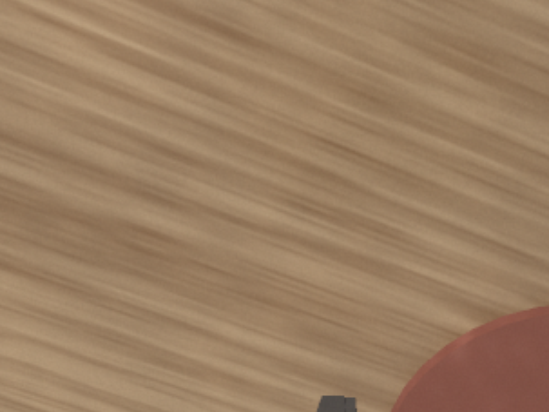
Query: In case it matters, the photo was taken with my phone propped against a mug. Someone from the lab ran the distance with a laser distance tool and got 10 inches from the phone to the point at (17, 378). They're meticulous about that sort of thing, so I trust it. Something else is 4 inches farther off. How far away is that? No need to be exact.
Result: Going by the figure you gave, it's 14 inches.
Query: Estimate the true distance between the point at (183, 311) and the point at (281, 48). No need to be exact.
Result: The straight-line distance between the point at (183, 311) and the point at (281, 48) is 3 inches.
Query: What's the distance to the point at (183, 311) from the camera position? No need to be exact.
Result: The camera sees the point at (183, 311) at a depth of 9 inches.
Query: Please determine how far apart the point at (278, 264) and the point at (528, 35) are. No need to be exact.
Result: Going straight from the point at (278, 264) to the point at (528, 35) covers 4 inches.
